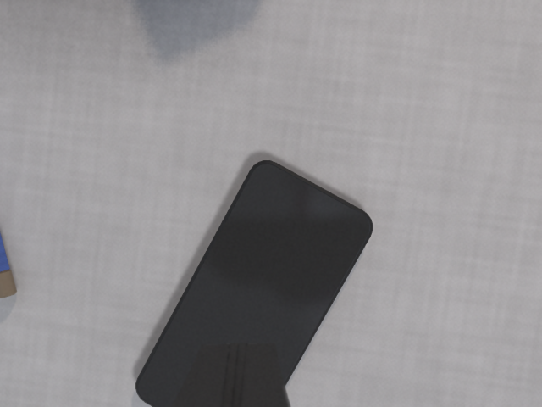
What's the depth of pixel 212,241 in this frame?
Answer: Pixel 212,241 sits about 249 millimeters away.
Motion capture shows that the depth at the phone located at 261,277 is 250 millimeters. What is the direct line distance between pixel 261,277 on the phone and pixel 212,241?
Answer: Straight line: 31 millimeters.
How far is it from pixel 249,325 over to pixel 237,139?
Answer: Straight line: 95 millimeters.
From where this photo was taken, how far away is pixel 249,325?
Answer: That's 252 millimeters.
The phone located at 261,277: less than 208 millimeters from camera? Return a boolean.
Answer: False
